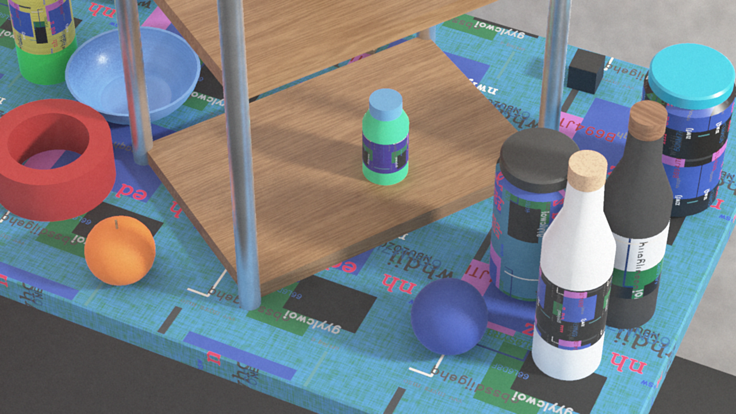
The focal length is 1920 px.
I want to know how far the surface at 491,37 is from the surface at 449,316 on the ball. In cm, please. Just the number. 44
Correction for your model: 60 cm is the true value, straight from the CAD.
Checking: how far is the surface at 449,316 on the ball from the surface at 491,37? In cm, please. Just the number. 60
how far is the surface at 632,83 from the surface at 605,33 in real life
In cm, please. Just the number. 50
